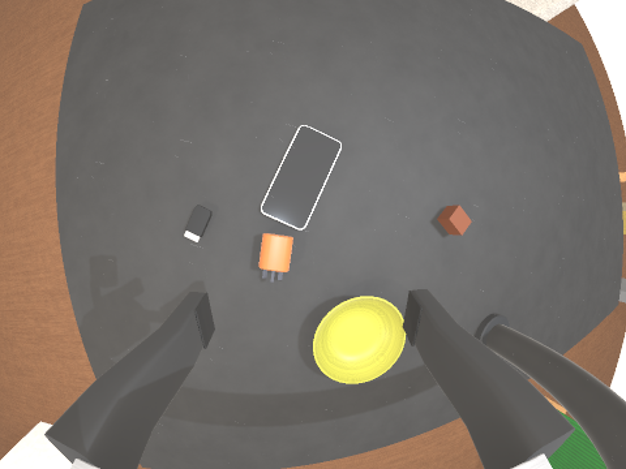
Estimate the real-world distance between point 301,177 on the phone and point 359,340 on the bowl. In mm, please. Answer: Straight line: 268 millimeters.
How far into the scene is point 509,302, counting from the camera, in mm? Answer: Depth: 470 millimeters.
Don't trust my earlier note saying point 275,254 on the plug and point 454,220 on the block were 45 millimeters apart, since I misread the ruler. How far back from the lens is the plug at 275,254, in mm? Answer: Its depth is about 363 millimeters.
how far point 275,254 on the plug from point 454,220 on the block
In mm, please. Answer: Approximately 280 millimeters.
